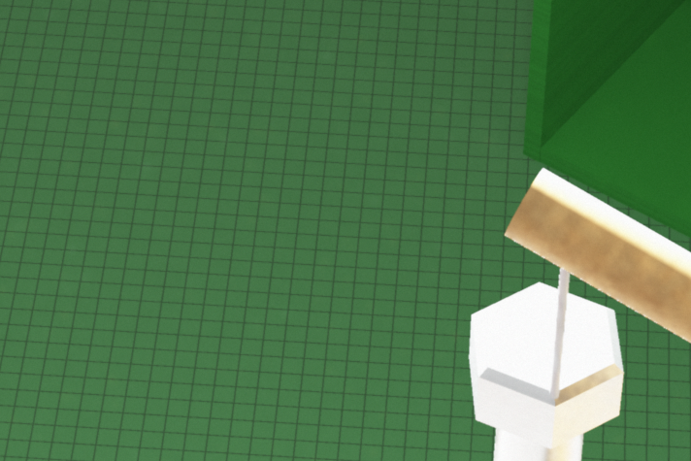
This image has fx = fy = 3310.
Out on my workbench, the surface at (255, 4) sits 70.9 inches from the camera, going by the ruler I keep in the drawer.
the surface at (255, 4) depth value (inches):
70.9
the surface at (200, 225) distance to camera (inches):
66.3
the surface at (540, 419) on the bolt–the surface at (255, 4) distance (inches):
49.7
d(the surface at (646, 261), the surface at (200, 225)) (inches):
46.5
